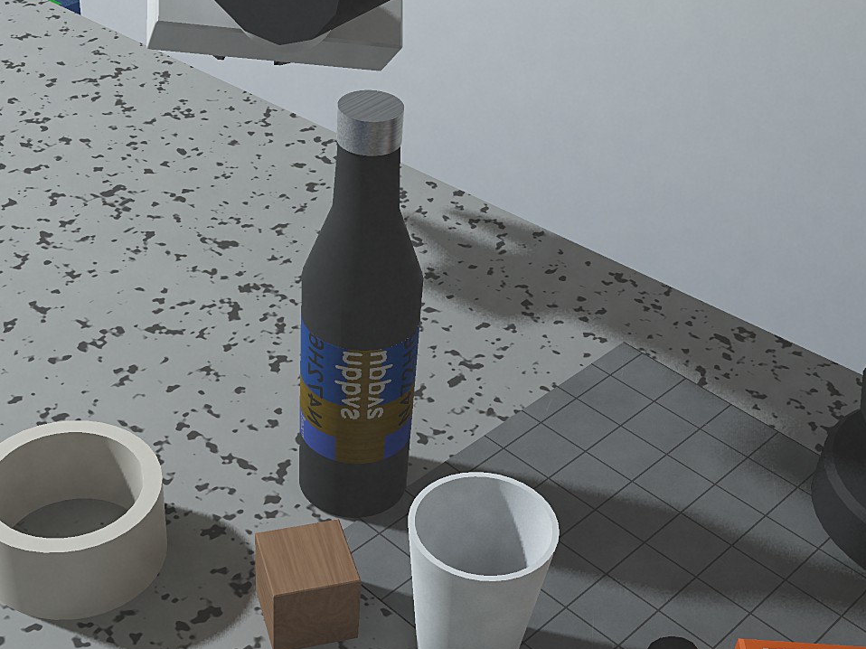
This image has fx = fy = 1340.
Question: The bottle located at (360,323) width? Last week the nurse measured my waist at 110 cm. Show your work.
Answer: Distance ~ 65.1 cm
Edge pixels: (301, 303), (420, 305)
Span in pixels = sqrt((420 - 301)**2 + (305 - 303)**2) = 119 px
Real span = distance * span in pixels / focal length = 65.1 * 119 / 1340 = 5.8 cm
